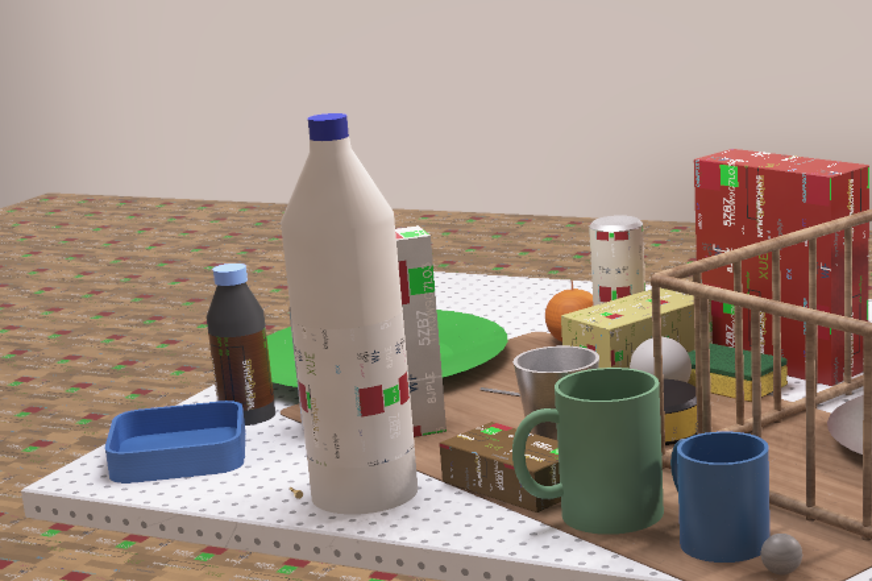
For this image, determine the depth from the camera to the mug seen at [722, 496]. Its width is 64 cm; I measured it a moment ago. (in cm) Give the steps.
64 cm can't be right, so I'll go by the picture.
True size ≈ 6.4 cm
Edge pixels: (679, 497), (769, 496)
Size in pixels = sqrt((769 - 679)^2 + (497 - 496)^2) = 90 px
Focal length ≈ 1660 px
Distance = focal length * true size / size in pixels = 1660 * 6.4 / 90 = 118.0 cm
